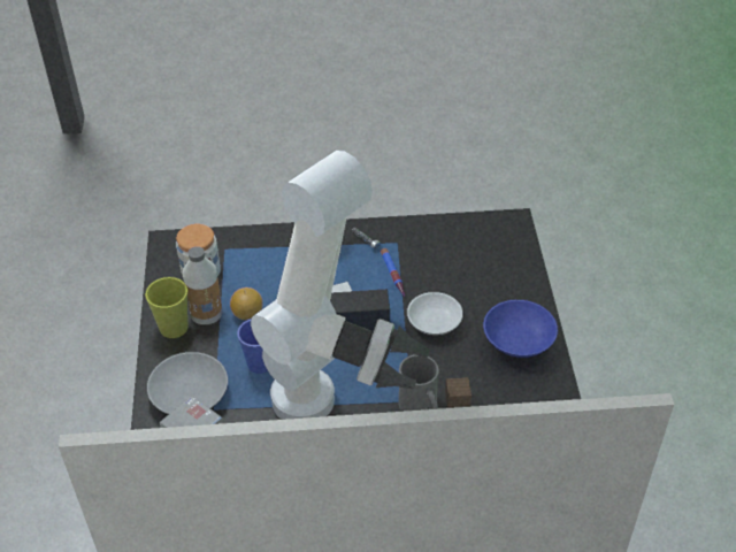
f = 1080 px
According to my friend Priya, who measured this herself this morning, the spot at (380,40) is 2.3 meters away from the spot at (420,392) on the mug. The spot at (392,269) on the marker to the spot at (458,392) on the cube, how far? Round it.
Approx. 0.4 meters.
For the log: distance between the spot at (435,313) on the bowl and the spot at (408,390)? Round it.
Approx. 0.3 meters.
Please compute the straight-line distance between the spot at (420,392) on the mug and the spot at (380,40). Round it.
2.3 meters.
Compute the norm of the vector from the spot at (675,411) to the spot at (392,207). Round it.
Approx. 1.1 meters.
